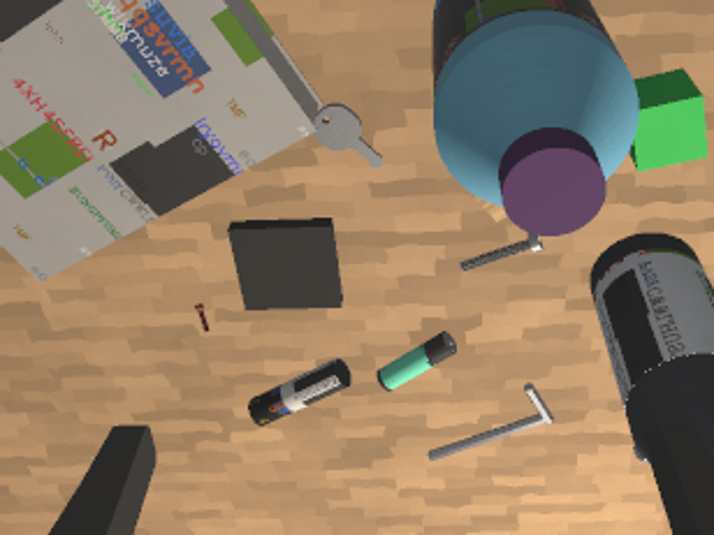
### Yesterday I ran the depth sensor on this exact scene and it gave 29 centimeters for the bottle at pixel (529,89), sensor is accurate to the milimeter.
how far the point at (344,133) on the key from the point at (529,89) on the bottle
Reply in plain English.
I get 20 centimeters.

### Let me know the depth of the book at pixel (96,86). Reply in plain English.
It's 43.6 centimeters away.

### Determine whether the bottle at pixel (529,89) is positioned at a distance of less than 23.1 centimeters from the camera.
Nope

